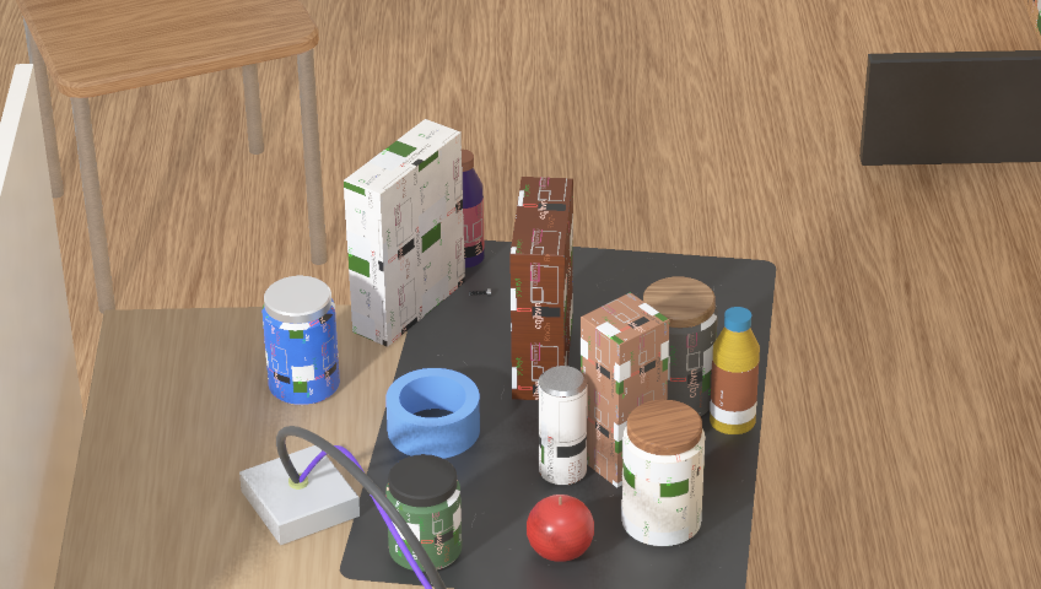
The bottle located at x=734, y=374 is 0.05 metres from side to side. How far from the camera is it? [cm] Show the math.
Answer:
Real size ≈ 5.0 cm (as stated)
Edge pixels: (713, 369), (758, 371)
Size in the image = √((758 − 713)² + (371 − 369)²) = 45 px
Focal length ≈ 2540 px
Depth = focal length × real size ÷ size in the image = 2540 × 5.0 ÷ 45 = 282.2 cm
